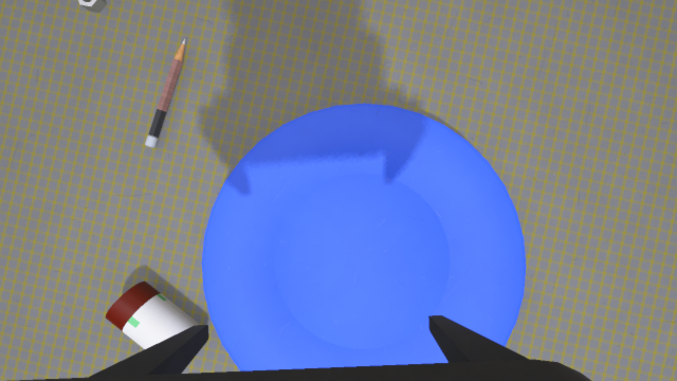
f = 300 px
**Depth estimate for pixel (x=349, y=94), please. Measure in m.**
0.245

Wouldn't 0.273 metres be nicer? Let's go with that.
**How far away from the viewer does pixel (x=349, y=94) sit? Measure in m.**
0.245

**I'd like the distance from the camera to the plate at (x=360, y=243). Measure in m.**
0.239

